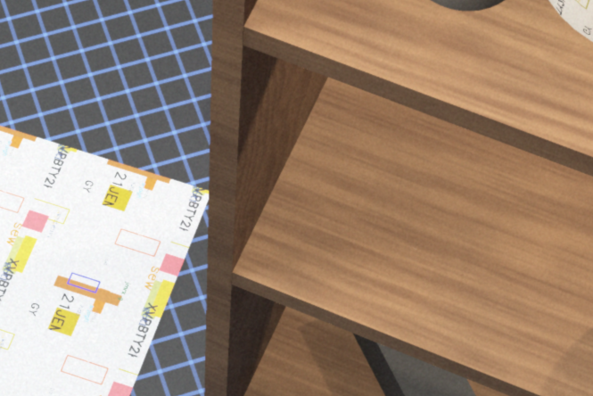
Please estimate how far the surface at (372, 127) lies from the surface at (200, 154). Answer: 10in
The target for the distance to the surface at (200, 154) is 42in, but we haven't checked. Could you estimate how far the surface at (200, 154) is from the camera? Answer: 46in
